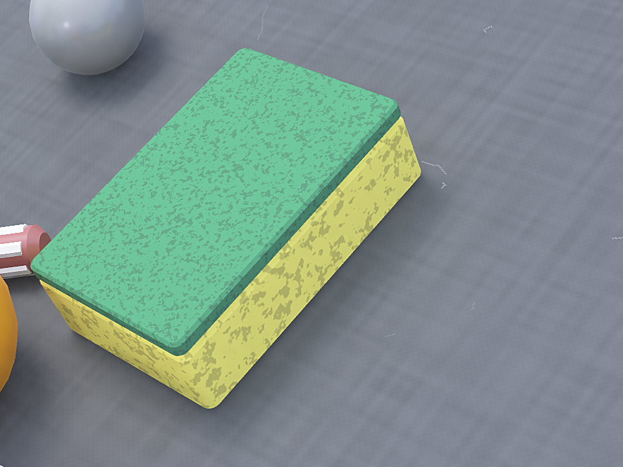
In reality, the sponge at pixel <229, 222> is 7 centimeters wide.
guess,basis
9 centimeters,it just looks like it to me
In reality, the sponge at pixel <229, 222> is 7 centimeters wide.
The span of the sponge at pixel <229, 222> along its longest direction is 11 centimeters.
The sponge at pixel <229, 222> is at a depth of 43 centimeters.
